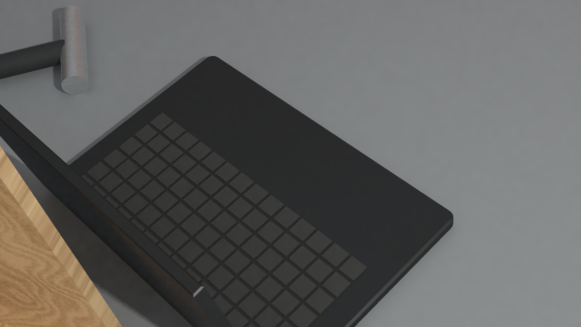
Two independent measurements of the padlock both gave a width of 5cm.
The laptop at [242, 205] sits 70cm from the camera.
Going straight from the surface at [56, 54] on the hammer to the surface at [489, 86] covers 44cm.
